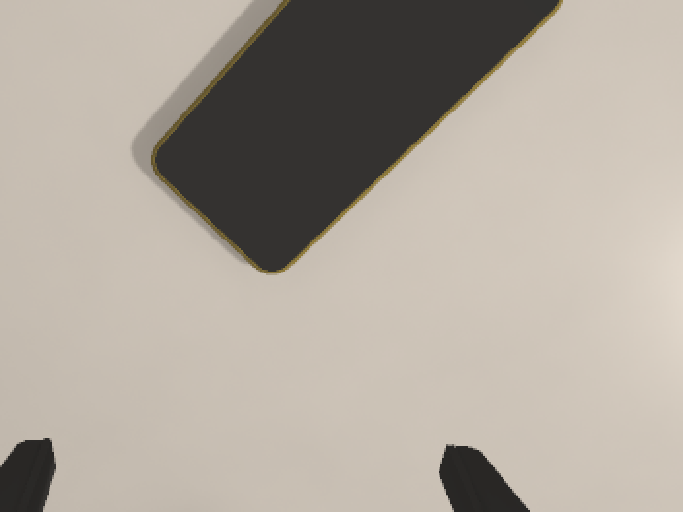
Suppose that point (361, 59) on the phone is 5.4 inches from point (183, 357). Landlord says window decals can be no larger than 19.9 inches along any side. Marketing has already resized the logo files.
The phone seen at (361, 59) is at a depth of 8.4 inches.
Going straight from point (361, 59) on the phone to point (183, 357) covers 5.4 inches.
